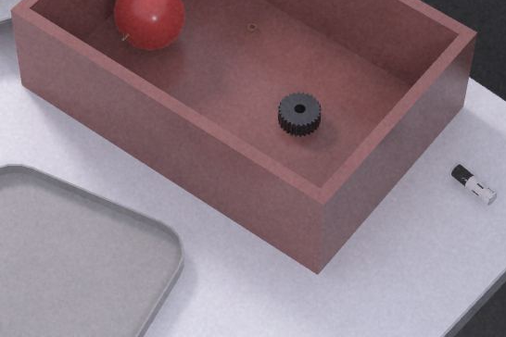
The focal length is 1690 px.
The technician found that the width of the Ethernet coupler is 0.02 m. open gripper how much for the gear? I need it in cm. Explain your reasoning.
Distance: about 172.5 cm
Endpoints: (278, 114), (320, 114)
Size in pixels = 320 - 278 = 42 px
Actual size = distance * size in pixels / focal length = 172.5 * 42 / 1690 = 4.3 cm
